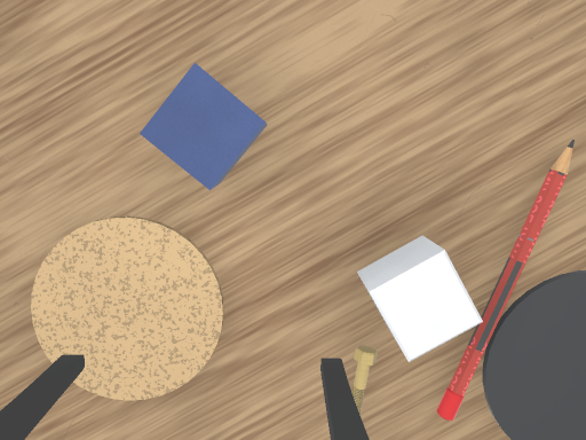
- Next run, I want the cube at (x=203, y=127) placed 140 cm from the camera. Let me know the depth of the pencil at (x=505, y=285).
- Close to 23.7 cm.
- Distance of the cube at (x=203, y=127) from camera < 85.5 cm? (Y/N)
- Y
